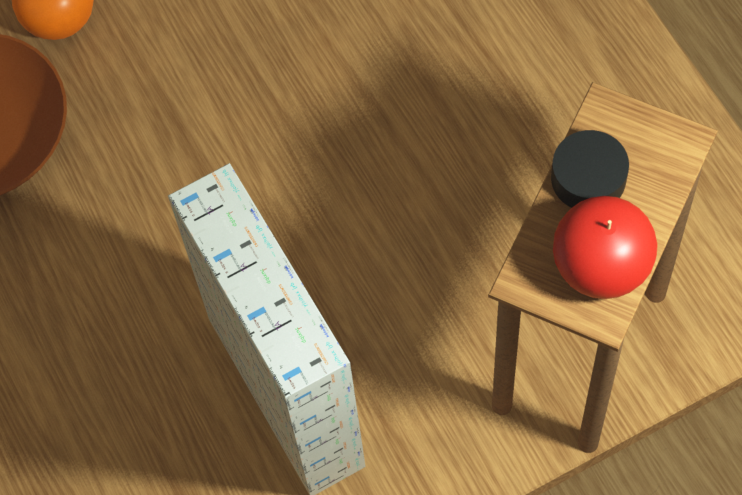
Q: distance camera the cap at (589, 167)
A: Somewhere near 4.4 ft.
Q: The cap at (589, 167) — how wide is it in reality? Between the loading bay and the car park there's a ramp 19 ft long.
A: Just about 0.2 ft.
